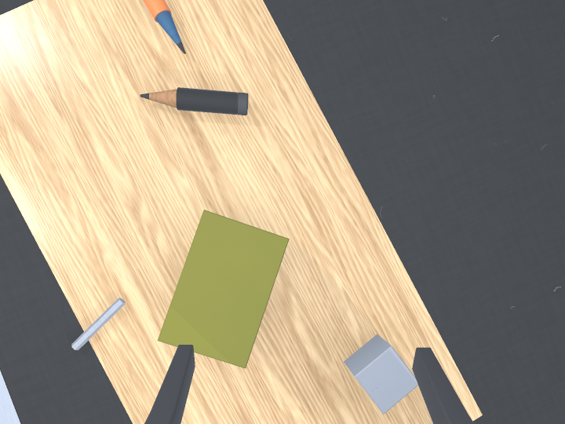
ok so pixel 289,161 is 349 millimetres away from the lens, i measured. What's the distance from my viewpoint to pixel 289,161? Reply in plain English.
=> The camera is 349 millimetres from pixel 289,161.
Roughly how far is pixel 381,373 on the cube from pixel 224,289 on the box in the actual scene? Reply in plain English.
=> 136 millimetres
